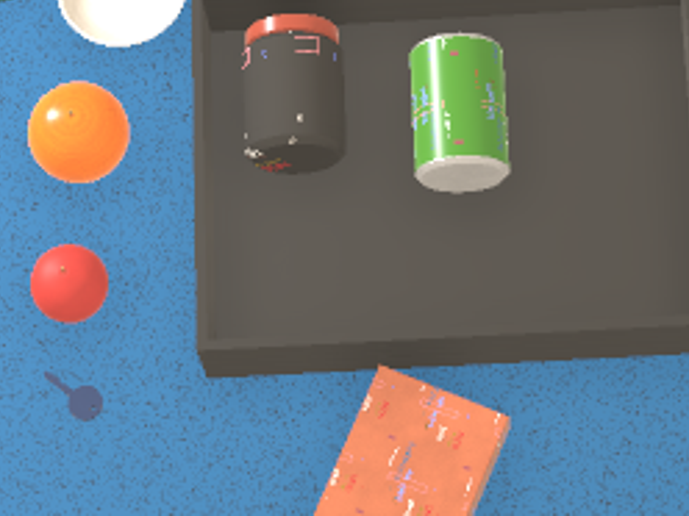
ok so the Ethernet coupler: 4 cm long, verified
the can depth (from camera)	252 cm
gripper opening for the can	7 cm
